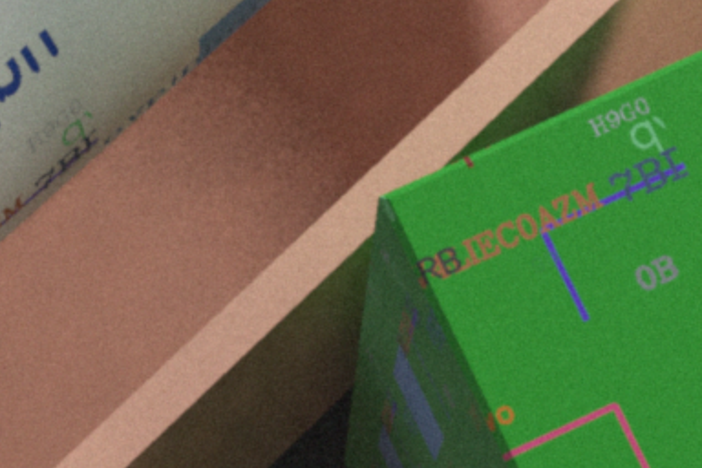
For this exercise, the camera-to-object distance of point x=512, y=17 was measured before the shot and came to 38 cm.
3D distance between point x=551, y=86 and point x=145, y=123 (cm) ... 9.2
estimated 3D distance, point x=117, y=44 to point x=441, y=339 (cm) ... 6.9
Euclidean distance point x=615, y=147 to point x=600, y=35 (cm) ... 7.7
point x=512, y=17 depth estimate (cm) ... 38
